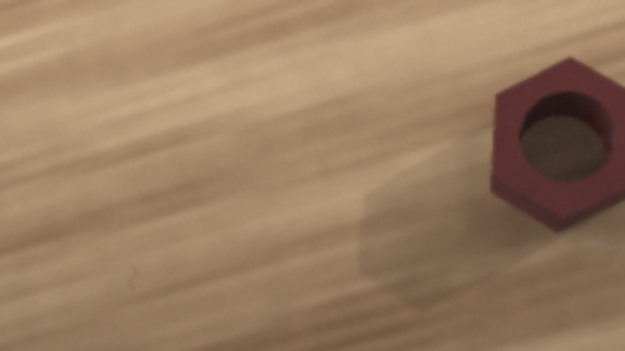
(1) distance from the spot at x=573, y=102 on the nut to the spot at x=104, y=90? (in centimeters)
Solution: 7.2 cm
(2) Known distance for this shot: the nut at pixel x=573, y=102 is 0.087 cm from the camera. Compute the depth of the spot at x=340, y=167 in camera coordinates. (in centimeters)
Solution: 13 cm
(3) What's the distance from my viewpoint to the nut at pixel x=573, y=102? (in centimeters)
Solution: About 12 cm, going by the photo. Is 0.087 cm a typo?
